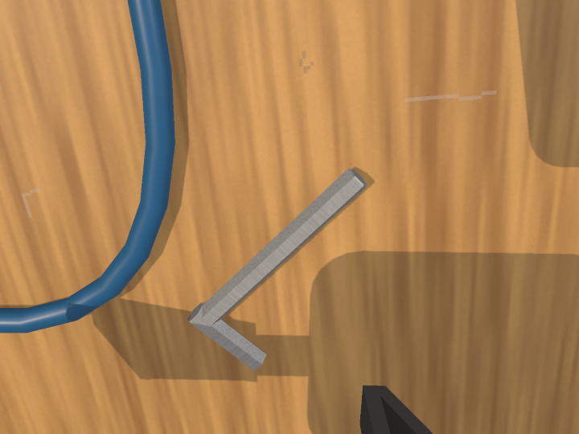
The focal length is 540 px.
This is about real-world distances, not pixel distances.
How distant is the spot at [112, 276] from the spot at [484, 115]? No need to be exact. My estimate is 0.09 meters.
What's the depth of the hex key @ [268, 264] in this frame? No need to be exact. It's roughly 0.12 meters from the lens.
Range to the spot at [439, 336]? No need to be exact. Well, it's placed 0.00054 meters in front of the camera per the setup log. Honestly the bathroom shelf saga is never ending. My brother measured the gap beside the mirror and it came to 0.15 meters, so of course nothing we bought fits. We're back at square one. Roughly 0.13 meters. The 0.00054 meters figure must have the wrong number or unit.
